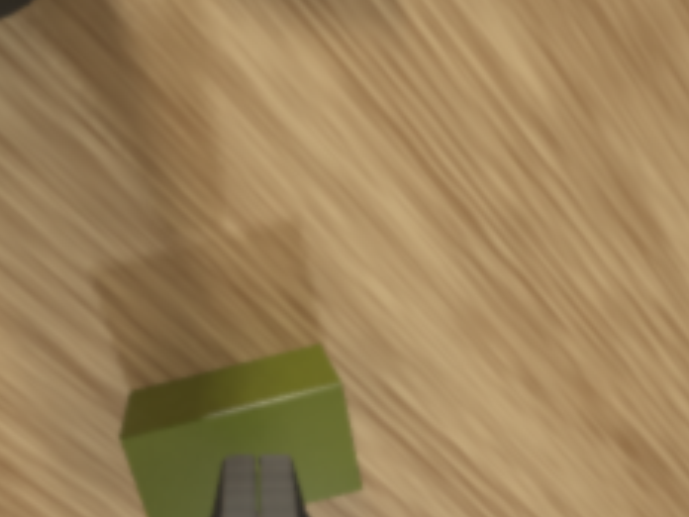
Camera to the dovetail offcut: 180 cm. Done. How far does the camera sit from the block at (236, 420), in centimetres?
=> 18.4
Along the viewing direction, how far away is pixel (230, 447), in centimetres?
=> 18.5
